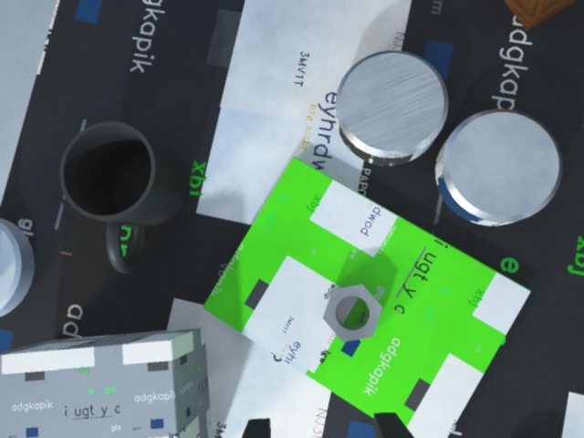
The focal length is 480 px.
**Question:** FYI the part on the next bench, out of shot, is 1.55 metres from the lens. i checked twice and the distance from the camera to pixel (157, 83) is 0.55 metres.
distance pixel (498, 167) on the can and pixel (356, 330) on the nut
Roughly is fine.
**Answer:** 0.2 metres

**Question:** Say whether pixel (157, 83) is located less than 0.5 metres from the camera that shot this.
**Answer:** No

